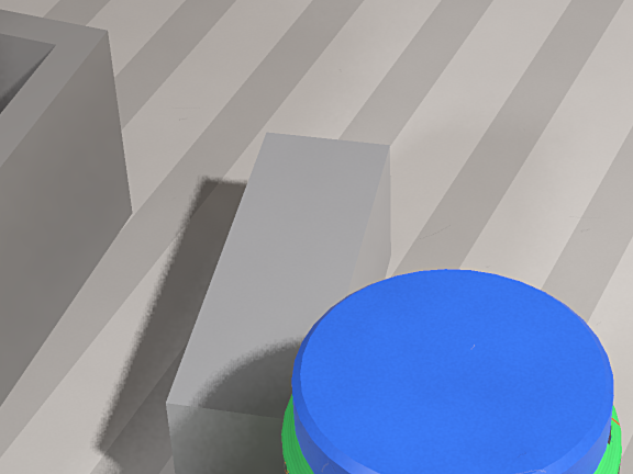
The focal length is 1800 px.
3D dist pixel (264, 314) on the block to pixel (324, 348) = 9.2 centimetres
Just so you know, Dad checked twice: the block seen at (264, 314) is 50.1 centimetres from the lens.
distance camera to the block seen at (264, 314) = 50.1 centimetres
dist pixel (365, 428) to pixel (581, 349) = 5.4 centimetres
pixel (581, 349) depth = 40.8 centimetres
